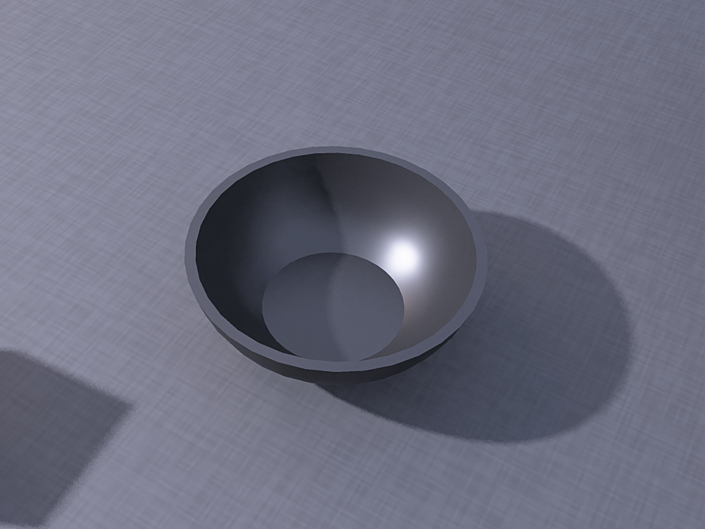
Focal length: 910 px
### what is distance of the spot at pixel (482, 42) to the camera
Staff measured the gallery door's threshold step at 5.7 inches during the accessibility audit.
~14.5 inches

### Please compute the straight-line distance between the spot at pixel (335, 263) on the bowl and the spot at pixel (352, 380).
~2.3 inches

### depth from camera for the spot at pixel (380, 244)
~11.1 inches

